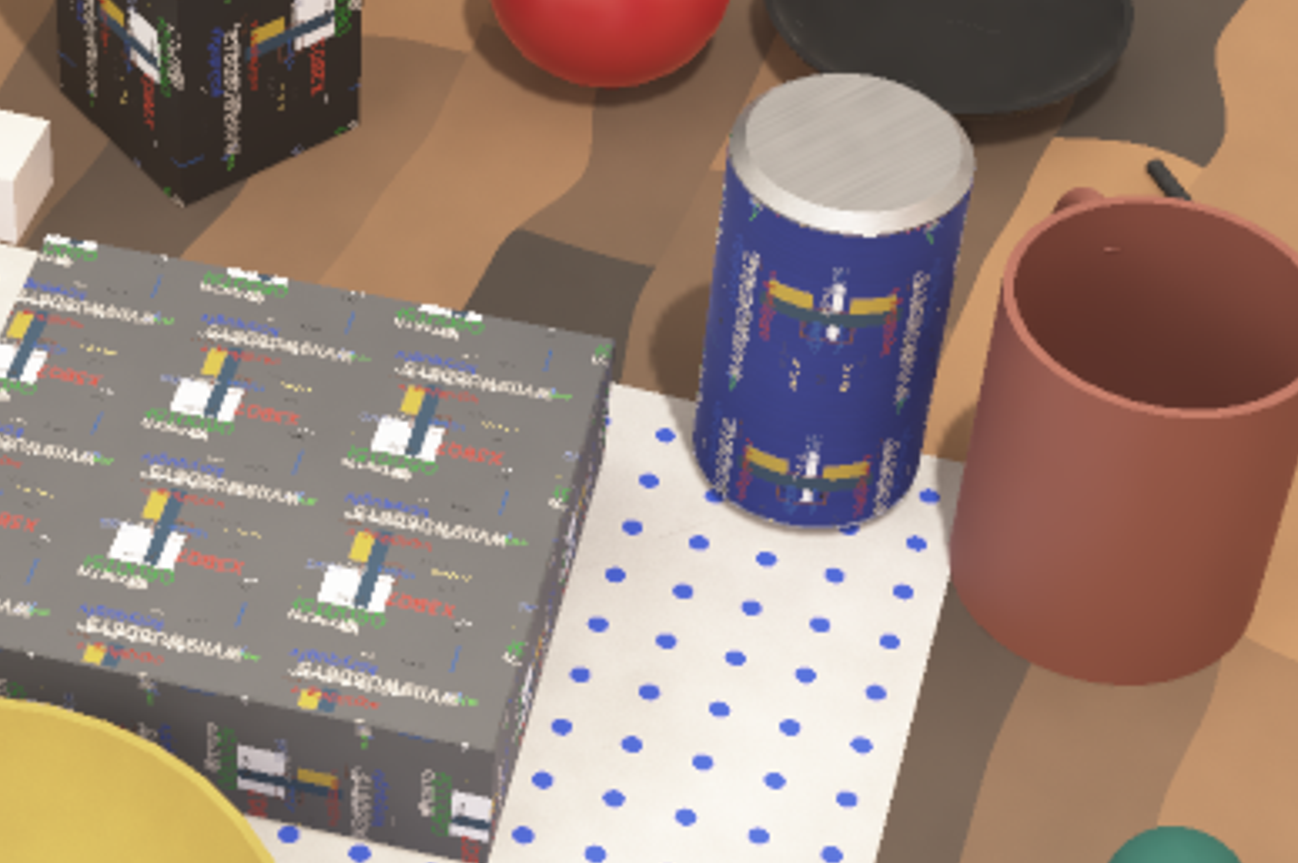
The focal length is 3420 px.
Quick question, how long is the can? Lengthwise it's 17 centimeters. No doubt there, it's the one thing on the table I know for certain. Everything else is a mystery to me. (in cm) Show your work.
Actual span = 17.0 cm (given)
There's nothing to calculate: the length is 17.0 cm.
